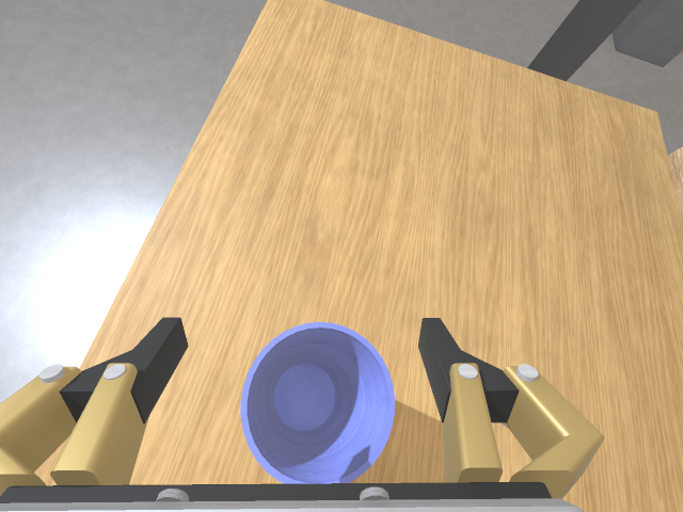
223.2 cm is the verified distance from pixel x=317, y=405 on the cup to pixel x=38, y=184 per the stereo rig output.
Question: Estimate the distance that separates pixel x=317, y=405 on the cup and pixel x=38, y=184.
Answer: 223.2 cm

